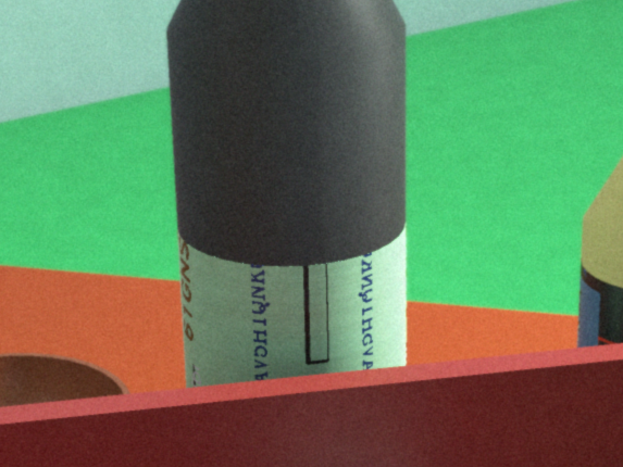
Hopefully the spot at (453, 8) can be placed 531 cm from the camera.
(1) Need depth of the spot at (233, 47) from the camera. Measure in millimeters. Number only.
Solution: 568
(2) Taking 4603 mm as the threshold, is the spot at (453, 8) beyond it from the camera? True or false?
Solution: False.
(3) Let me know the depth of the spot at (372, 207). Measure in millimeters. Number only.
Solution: 598
